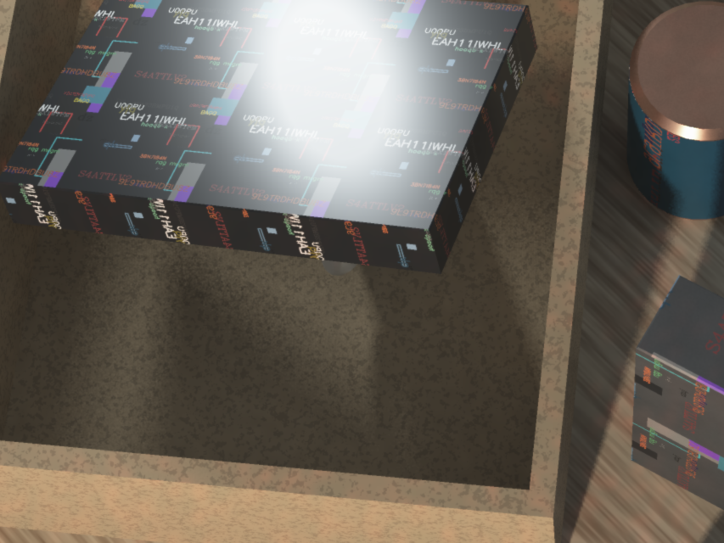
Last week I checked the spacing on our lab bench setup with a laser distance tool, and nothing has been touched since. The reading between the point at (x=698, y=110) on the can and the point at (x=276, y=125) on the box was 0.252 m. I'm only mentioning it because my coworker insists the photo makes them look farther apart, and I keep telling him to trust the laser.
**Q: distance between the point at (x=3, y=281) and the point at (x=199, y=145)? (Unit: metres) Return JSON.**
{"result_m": 0.184}

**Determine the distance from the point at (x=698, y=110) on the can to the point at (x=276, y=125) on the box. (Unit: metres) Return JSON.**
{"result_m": 0.252}

